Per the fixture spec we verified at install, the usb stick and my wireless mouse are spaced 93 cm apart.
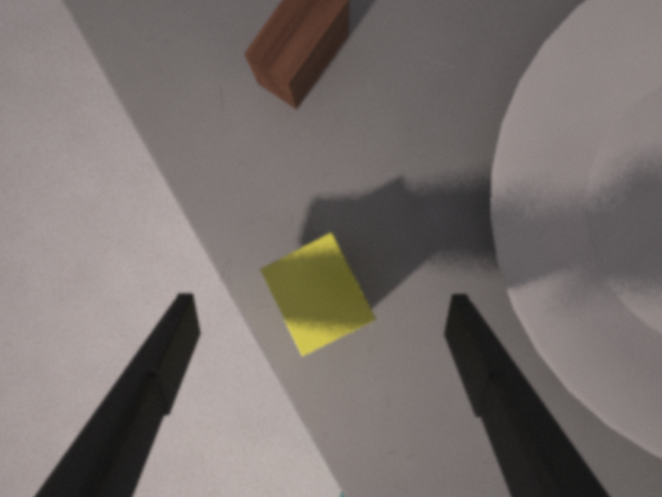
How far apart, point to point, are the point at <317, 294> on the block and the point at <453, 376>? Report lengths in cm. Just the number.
8.6
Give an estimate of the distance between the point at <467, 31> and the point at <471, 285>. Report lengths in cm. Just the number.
12.3
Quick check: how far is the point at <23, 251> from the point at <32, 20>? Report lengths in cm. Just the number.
66.6
